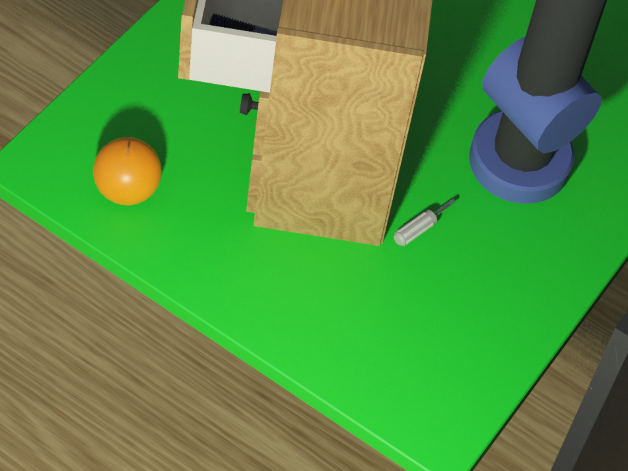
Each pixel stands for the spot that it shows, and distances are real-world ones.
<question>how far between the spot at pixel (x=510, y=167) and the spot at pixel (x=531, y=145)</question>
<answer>That's roughly 0.2 ft.</answer>
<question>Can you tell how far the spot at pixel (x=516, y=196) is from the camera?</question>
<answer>I'd say 7.4 ft.</answer>
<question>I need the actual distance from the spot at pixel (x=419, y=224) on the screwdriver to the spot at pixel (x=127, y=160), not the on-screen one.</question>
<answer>About 1.2 ft.</answer>
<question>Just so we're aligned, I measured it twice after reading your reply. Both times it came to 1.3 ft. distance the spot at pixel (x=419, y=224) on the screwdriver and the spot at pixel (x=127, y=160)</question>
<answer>It comes to 1.3 ft.</answer>
